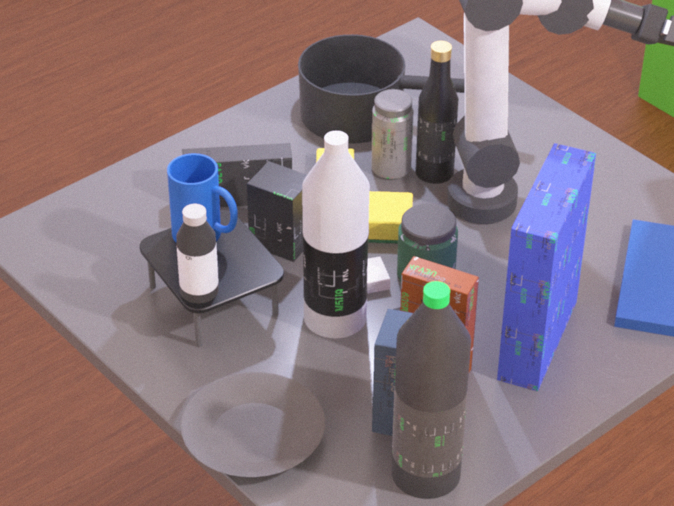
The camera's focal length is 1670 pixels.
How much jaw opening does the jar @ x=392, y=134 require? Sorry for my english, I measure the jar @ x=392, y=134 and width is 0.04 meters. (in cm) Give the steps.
True size ≈ 4.0 cm (your figure)
Answer: 4.0 cm
